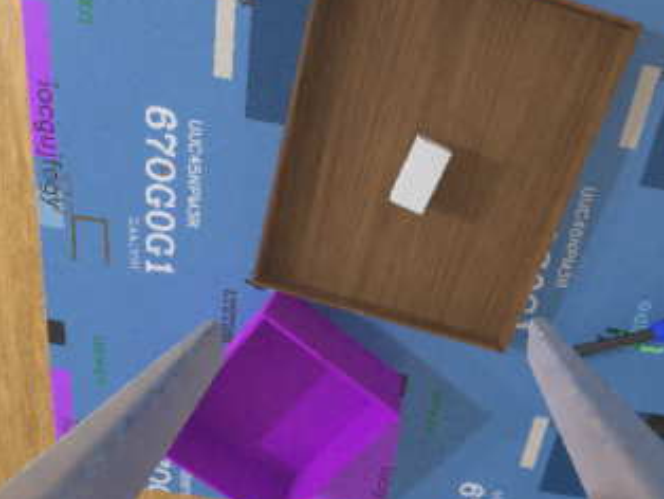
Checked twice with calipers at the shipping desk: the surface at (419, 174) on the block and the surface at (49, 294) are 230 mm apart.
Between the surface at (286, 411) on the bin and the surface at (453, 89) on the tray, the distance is 216 mm.
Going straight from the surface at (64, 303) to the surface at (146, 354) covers 55 mm.
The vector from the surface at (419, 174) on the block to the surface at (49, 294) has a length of 230 mm.
